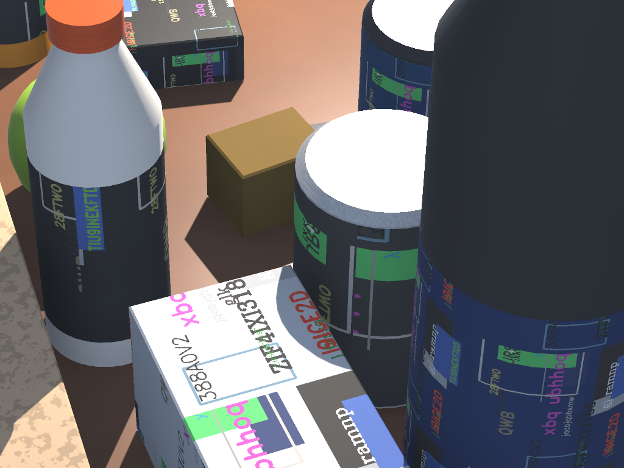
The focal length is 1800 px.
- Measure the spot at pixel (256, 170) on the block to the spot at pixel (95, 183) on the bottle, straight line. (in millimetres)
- 127 mm
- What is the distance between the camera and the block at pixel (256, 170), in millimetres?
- 829 mm
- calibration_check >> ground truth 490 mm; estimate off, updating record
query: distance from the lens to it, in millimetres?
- 490 mm
